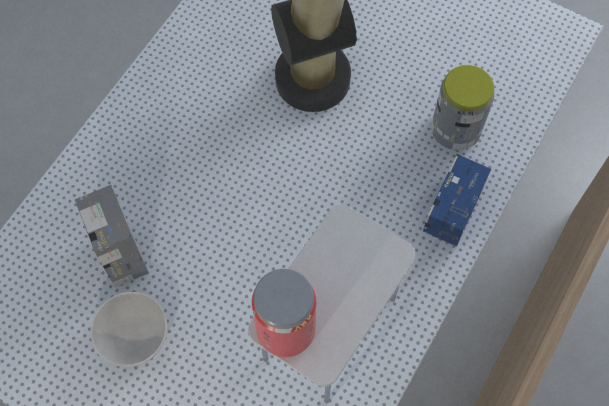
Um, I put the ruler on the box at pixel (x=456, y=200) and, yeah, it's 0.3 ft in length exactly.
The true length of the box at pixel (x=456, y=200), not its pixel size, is 0.3 ft.
